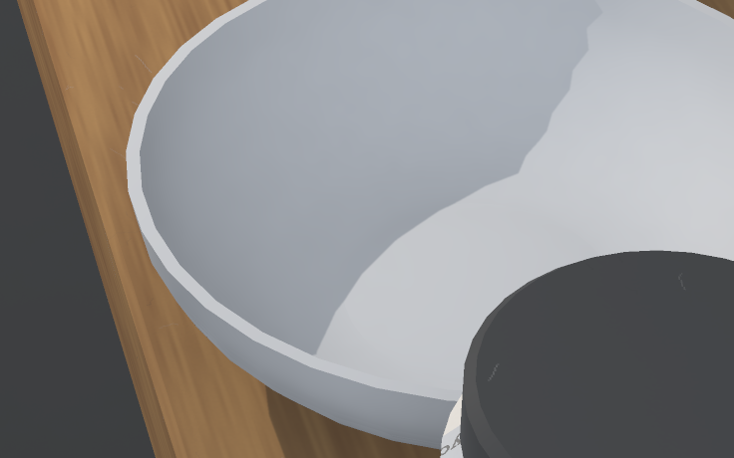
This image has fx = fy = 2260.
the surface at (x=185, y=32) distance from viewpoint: 23.9 in
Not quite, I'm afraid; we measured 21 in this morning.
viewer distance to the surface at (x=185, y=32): 21 in
